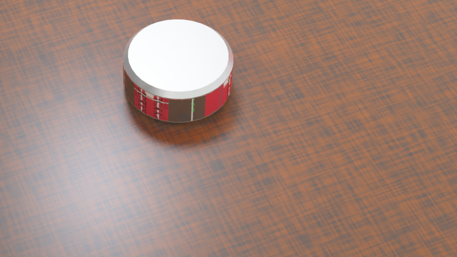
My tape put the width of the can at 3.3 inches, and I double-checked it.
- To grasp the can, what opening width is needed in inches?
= 3.3
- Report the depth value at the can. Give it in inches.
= 37.4
